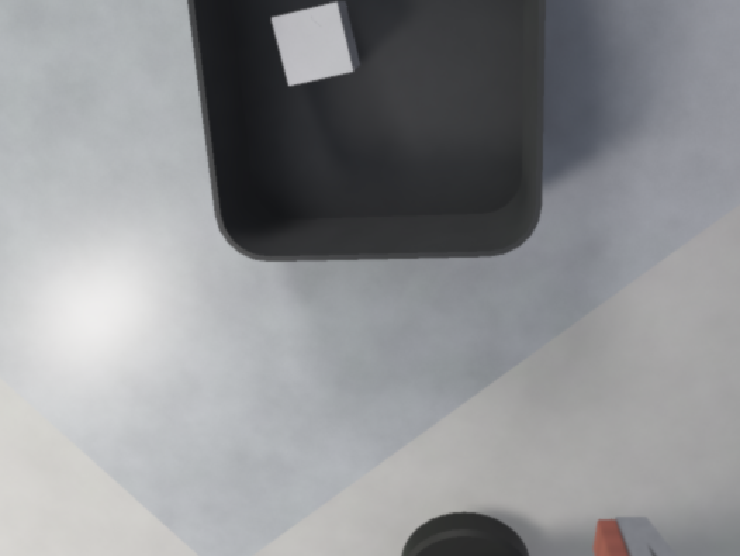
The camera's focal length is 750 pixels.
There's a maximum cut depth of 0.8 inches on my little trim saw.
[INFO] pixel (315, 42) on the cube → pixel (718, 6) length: 8.3 inches.
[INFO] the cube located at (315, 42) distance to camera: 14.7 inches.
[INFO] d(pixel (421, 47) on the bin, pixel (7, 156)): 10 inches.
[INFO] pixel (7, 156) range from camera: 17.7 inches.
